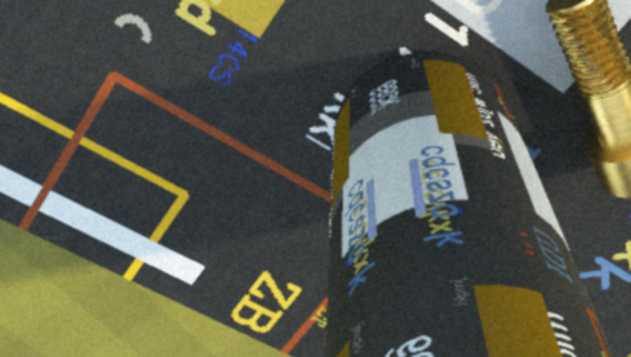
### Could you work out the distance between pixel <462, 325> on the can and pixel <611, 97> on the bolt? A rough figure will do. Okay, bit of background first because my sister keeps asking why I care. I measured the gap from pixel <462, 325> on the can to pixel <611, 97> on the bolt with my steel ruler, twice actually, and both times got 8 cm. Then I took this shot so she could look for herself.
8 cm

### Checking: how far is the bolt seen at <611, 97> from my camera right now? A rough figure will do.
14 cm

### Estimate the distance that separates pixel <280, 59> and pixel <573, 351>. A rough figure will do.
10 cm

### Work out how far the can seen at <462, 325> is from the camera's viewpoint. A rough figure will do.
8 cm

